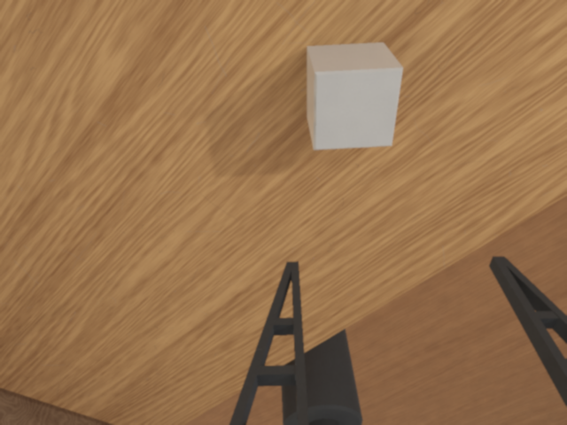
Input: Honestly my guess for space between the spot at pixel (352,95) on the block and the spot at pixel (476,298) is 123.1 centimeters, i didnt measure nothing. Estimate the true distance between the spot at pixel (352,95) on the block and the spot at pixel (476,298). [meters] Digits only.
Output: 1.592
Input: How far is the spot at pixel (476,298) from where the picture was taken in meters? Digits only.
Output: 1.572
